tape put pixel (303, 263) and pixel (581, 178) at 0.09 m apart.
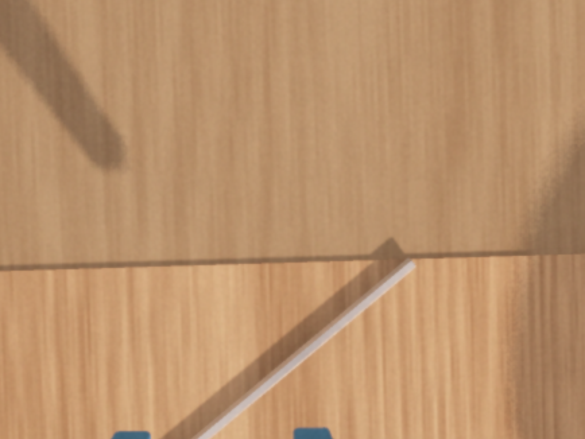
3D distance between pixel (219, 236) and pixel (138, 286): 0.03 m.
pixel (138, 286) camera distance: 0.19 m.
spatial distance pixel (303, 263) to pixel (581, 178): 0.09 m.
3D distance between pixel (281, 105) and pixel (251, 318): 0.06 m.
